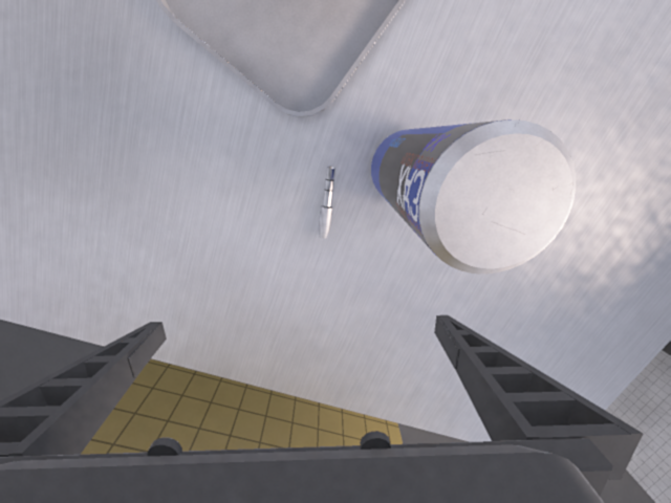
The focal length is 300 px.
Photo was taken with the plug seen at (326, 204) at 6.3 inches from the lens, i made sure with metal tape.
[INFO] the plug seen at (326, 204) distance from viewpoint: 6.3 inches
